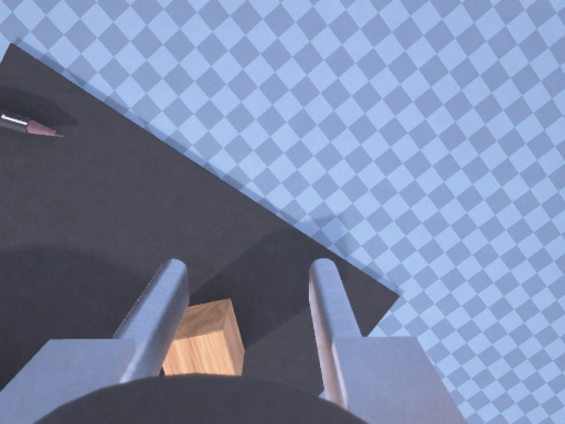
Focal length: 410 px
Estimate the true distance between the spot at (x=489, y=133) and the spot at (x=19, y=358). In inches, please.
12.9 inches

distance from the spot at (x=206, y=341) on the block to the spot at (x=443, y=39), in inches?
8.3 inches

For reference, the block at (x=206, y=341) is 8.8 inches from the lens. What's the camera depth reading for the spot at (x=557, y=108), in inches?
9.3 inches

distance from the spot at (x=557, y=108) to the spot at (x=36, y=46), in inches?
11.7 inches

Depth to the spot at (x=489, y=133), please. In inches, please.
9.4 inches

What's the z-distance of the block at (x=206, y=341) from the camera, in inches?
8.8 inches

